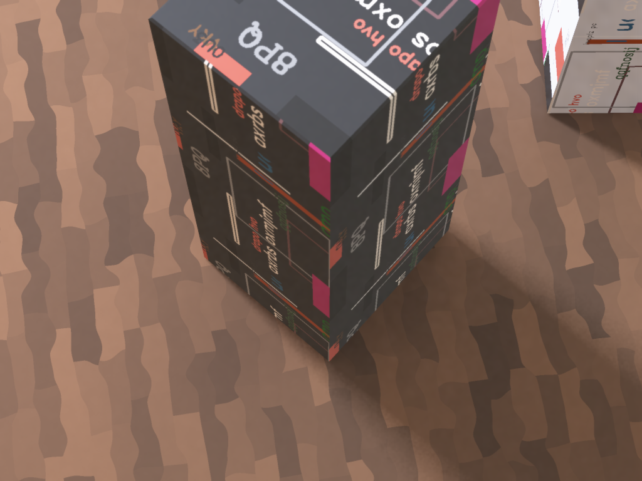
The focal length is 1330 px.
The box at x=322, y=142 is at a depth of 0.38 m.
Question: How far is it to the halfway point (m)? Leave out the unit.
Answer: 0.19

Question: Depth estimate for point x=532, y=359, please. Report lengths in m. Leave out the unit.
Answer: 0.562

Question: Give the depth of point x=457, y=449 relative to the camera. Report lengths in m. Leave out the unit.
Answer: 0.547

